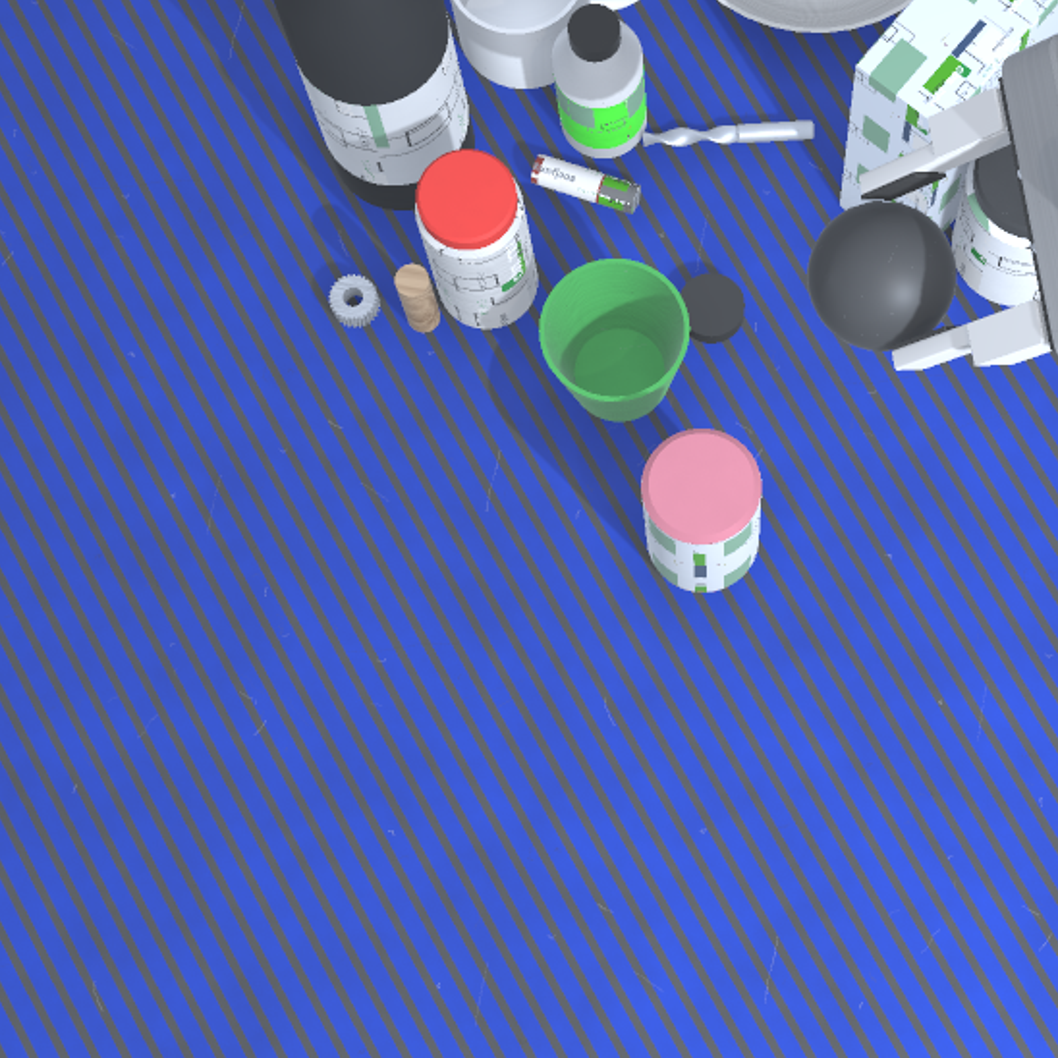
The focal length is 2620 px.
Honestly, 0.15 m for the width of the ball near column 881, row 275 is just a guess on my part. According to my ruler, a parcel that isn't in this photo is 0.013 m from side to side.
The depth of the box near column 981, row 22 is 1.4 m.
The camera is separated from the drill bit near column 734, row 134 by 1.6 m.
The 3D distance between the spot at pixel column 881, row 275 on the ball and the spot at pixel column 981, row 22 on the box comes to 0.24 m.
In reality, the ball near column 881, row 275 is 0.07 m wide.
